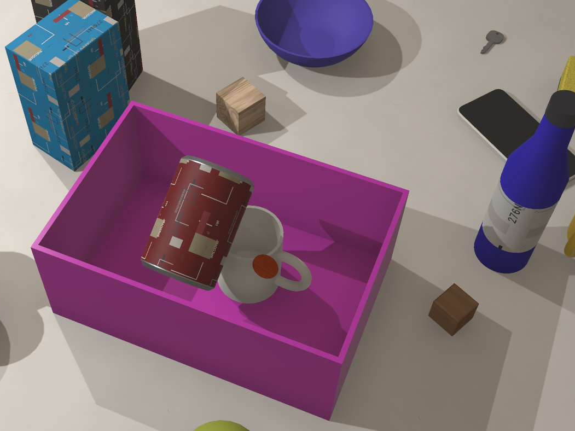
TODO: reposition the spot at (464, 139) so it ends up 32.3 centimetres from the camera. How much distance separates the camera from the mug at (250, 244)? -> 91 centimetres
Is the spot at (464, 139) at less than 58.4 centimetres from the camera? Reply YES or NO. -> NO
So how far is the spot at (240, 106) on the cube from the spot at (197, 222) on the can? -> 26.7 centimetres
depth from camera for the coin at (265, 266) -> 81.4 centimetres
